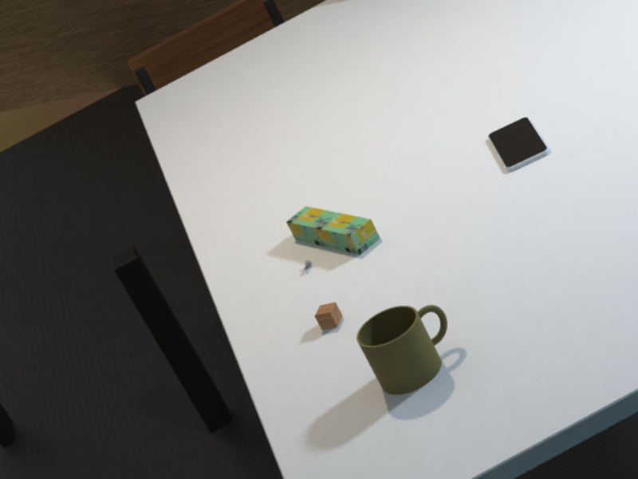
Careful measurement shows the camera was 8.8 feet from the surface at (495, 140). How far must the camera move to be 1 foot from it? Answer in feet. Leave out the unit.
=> 7.8
